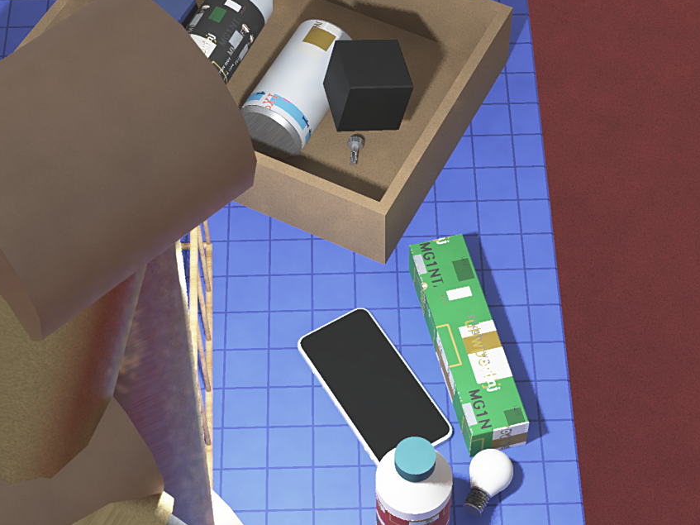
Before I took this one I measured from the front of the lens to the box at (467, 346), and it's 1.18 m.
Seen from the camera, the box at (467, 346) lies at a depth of 1.18 m.
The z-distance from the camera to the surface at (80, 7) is 1.36 m.
